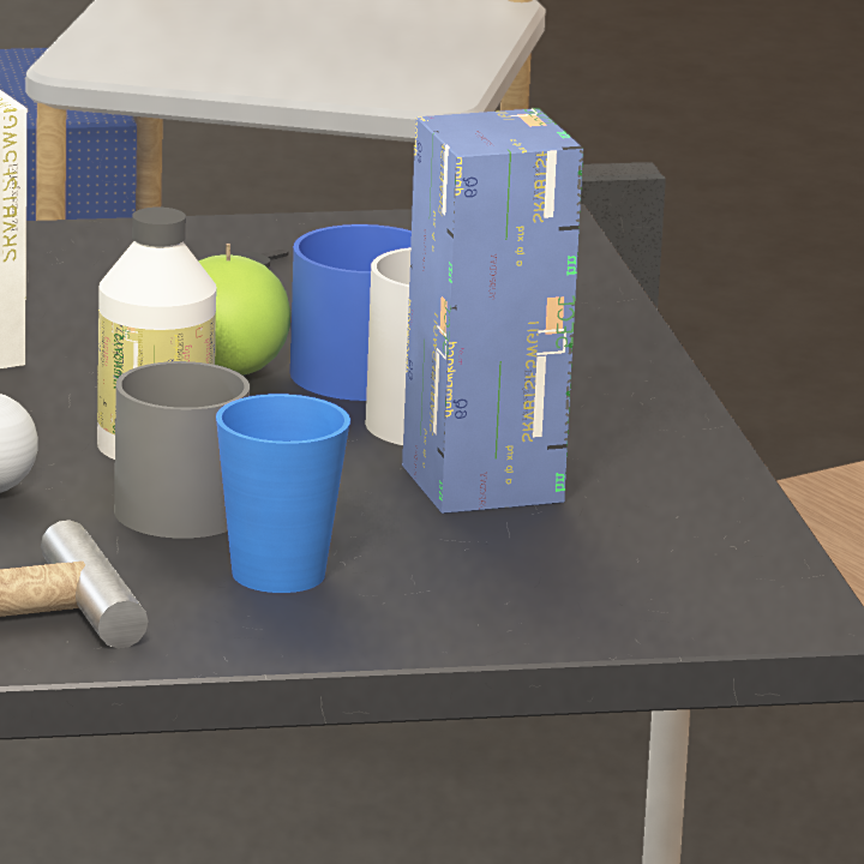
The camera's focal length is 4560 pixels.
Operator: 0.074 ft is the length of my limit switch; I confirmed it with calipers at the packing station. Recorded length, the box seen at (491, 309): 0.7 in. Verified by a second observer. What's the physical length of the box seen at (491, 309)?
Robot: I think there's been a mix-up: it looks like 0.7 ft, not 0.7 in.
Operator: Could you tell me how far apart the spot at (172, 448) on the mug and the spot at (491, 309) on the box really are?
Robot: 0.6 ft.
